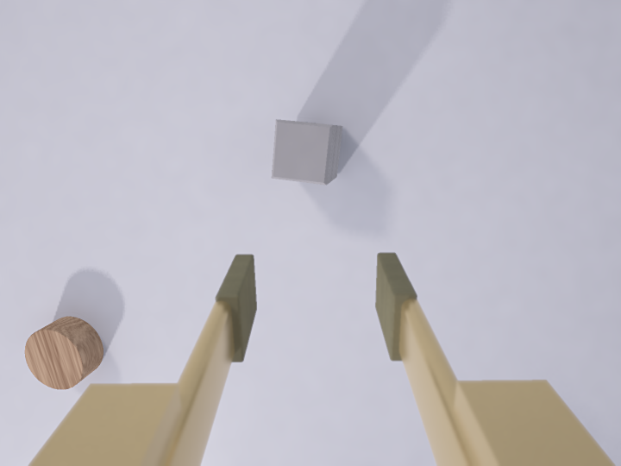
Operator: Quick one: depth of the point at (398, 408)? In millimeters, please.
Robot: Roughly 279 mm.
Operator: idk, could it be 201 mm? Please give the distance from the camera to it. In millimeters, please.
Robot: Roughly 279 mm.
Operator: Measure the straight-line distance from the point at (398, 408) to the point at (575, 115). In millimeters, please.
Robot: Roughly 199 mm.
